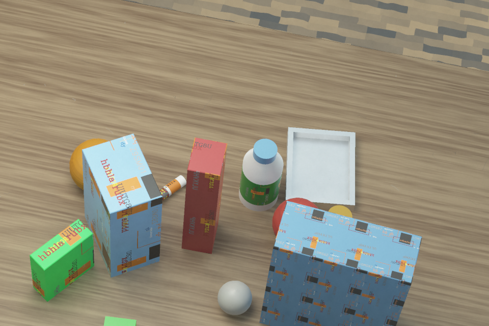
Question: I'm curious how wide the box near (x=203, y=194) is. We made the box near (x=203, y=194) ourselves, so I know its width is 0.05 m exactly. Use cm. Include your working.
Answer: Real size ≈ 5.0 cm (given)
There's nothing to calculate: the width is 5.0 cm.
